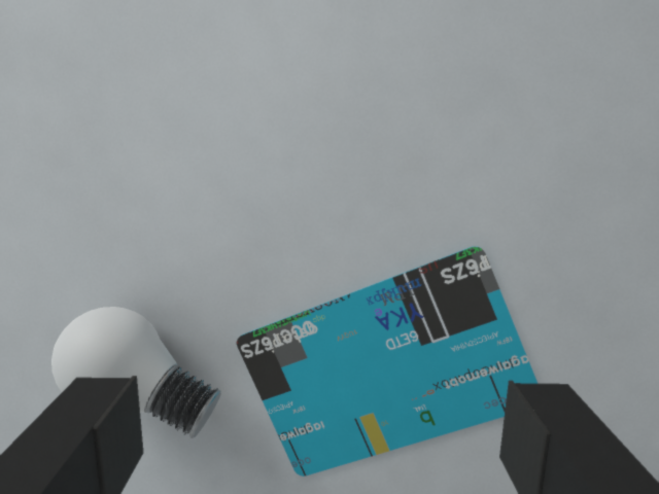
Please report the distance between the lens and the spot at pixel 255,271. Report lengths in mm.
160 mm.
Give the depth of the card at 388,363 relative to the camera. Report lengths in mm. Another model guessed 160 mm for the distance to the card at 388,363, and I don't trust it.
157 mm.
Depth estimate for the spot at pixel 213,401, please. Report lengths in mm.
152 mm.
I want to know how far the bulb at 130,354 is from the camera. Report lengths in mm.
146 mm.
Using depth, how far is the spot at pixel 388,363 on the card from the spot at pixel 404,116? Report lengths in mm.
77 mm.
